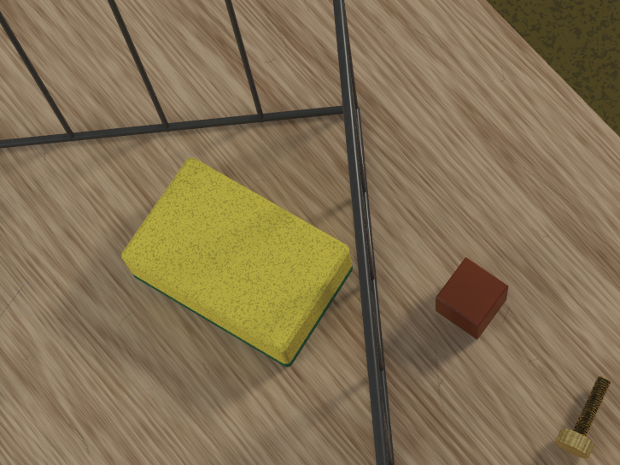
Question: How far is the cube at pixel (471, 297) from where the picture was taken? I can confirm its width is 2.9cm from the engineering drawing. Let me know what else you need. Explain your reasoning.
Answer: True size ≈ 2.9 cm (from the question)
Endpoints: (447, 281), (494, 314)
Size in the image = √((494 − 447)² + (314 − 281)²) = 57 px
Focal length ≈ 1510 px
Depth = focal length × true size / size in the image = 1510 × 2.9 / 57 = 76.8 cm
